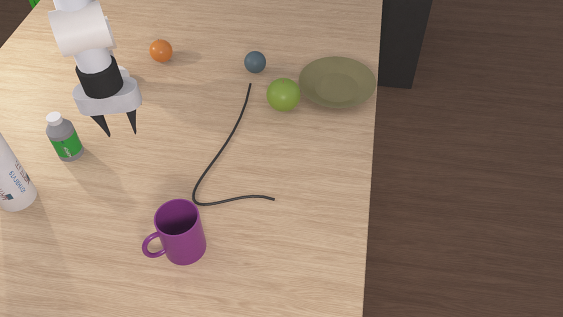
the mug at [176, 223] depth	0.985 metres
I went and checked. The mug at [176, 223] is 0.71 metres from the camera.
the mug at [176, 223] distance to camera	0.71 metres
